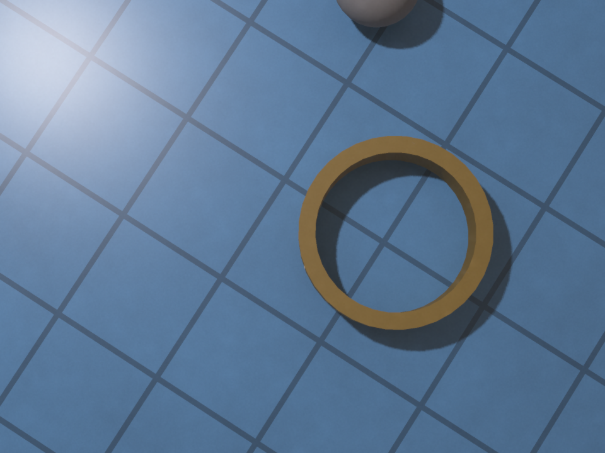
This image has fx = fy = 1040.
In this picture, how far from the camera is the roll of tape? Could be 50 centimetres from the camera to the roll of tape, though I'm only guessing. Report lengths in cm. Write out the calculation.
Actual size ≈ 9.1 cm
Opposite edges: (299, 232), (493, 232)
Apparent size = 493 - 299 = 194 px
Distance from the camera = focal length * actual size / apparent size = 1040 * 9.1 / 194 = 48.8 cm
